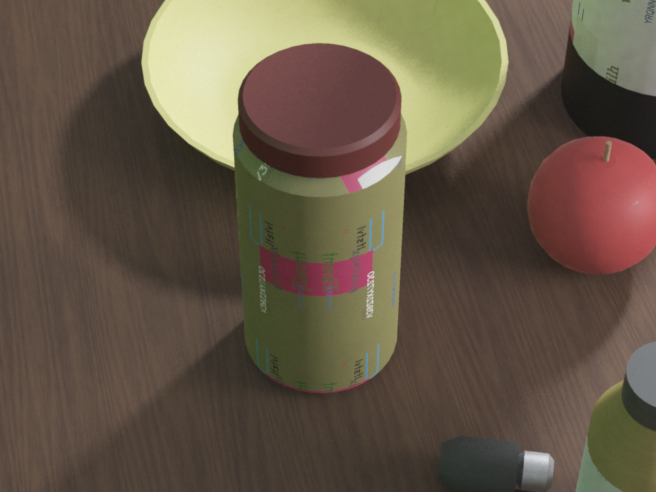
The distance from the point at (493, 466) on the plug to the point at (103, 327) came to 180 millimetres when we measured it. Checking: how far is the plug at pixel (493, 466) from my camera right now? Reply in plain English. The plug at pixel (493, 466) sits 625 millimetres from the camera.
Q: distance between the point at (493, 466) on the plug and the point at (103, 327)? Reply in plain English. Straight-line distance, the point at (493, 466) on the plug to the point at (103, 327): 180 millimetres.
